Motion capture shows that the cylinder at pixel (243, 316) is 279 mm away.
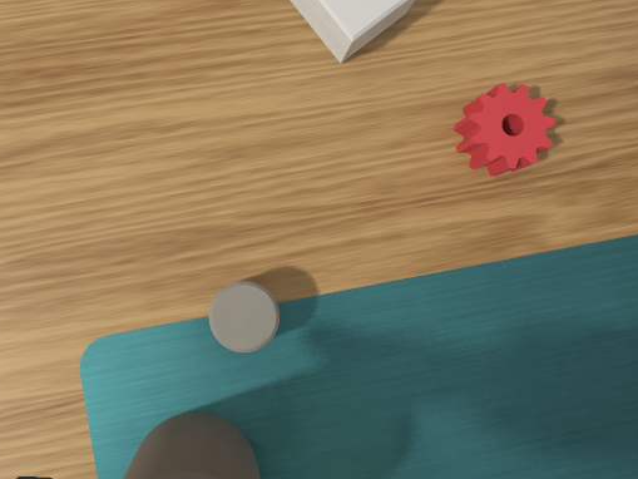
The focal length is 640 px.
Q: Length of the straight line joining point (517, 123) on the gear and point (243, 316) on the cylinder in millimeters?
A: 164
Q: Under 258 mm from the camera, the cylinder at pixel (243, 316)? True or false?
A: False
